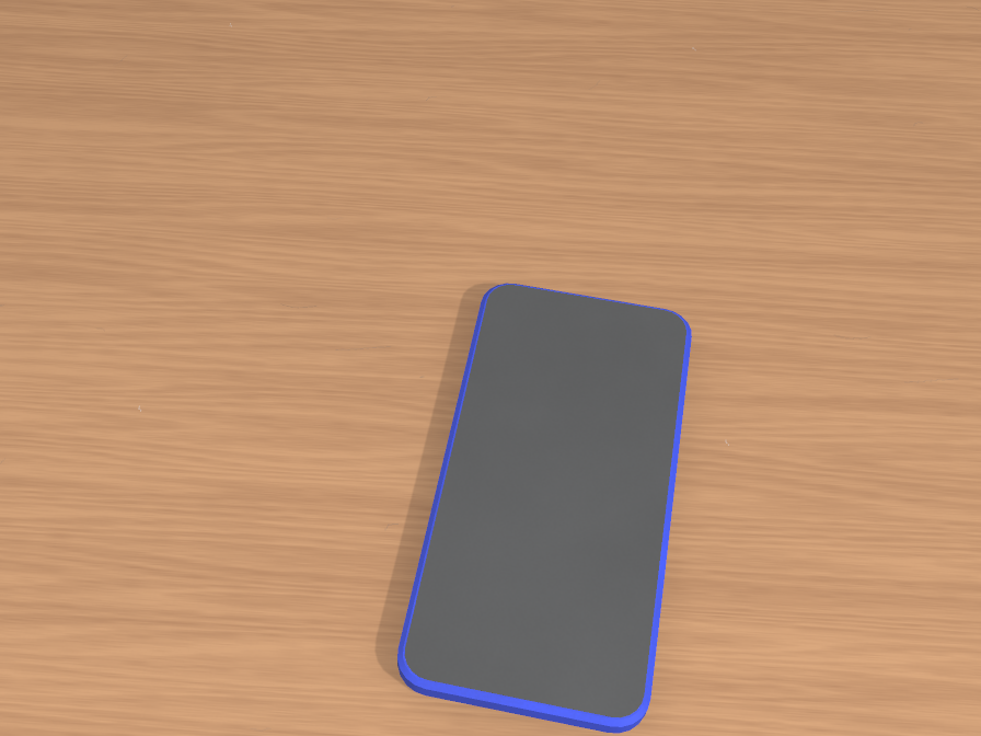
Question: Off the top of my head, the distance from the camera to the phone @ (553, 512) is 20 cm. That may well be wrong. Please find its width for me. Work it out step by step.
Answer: Distance from the camera ≈ 34.8 cm
Edge pixels: (438, 480), (669, 527)
Size in pixels = √((669 − 438)² + (527 − 480)²) = 236 px
Focal length ≈ 1190 px
Real size = distance from the camera × size in pixels ÷ focal length = 34.8 × 236 ÷ 1190 = 6.9 cm
